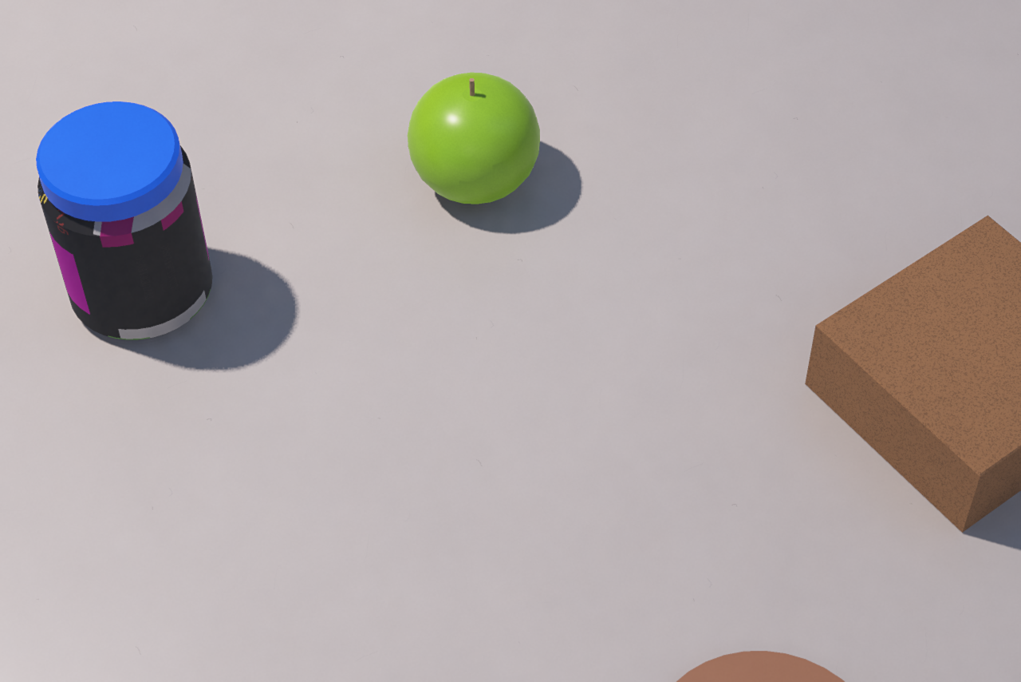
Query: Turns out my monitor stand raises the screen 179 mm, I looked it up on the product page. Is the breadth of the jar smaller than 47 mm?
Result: no
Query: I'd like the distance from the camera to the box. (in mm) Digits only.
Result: 886
